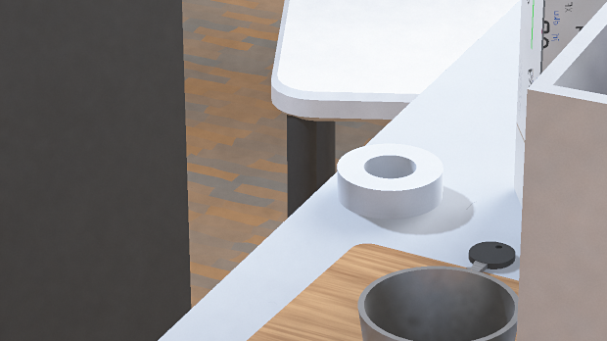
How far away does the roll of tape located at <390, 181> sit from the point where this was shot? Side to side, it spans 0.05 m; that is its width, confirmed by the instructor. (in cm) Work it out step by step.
True size ≈ 5.0 cm (from the question)
Edges: (337, 181), (442, 181)
Apparent size = 442 - 337 = 105 px
Focal length ≈ 2420 px
Depth = focal length × true size / apparent size = 2420 × 5.0 / 105 = 115.2 cm
